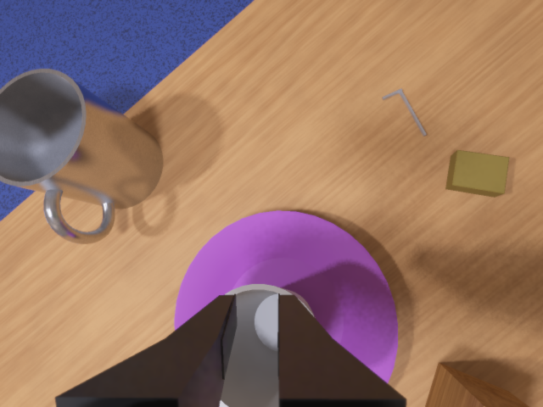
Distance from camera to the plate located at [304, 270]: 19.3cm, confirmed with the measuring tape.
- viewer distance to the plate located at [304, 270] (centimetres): 19.3
